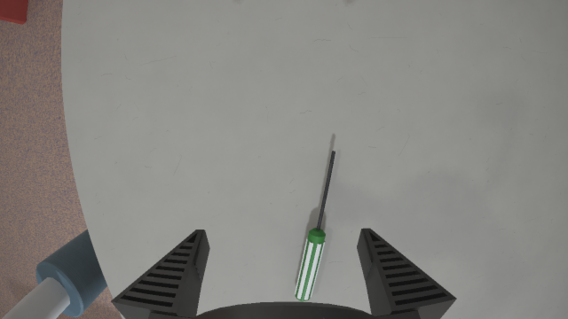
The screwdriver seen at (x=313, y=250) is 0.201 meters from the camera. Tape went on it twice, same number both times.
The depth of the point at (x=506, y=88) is 0.187 meters.
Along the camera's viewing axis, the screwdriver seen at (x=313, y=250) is 0.201 meters out.
